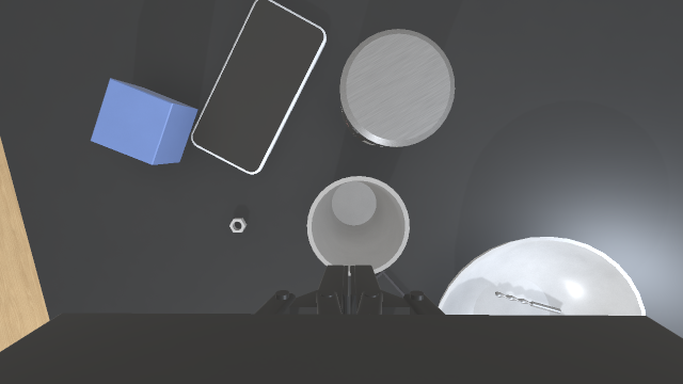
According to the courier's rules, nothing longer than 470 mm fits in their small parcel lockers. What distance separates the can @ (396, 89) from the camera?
Seen from the camera, the can @ (396, 89) lies at a depth of 240 mm.
